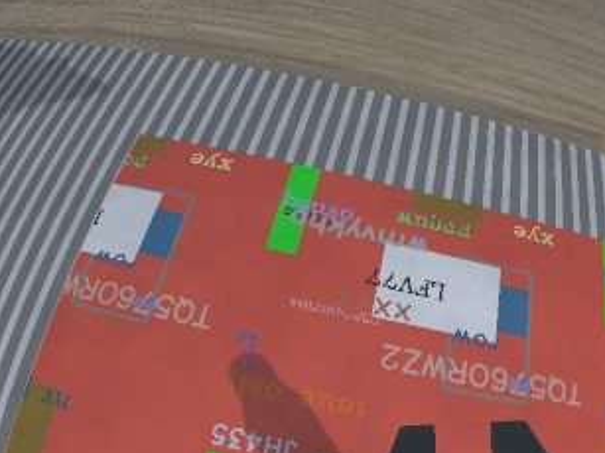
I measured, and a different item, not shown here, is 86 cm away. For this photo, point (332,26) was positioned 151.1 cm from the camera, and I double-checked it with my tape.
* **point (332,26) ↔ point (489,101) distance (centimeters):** 48.2
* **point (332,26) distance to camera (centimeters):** 151.1
